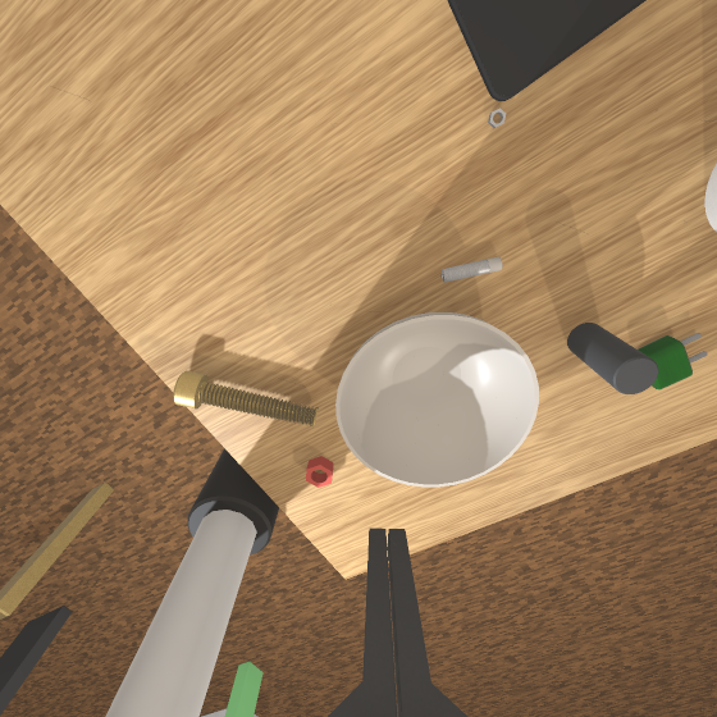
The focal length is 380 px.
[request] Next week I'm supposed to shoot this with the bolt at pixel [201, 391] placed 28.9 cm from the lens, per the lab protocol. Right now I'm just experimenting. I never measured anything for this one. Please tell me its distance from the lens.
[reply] 32.9 cm.
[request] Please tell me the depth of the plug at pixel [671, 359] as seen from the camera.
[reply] 30.3 cm.
